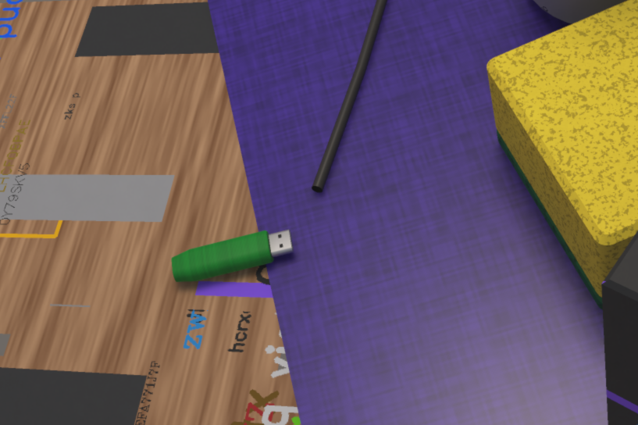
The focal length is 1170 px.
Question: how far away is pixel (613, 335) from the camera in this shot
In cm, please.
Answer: 17.4 centimeters.

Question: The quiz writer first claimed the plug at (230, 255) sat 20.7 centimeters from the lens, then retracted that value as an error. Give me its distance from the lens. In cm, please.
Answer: 36.1 centimeters.

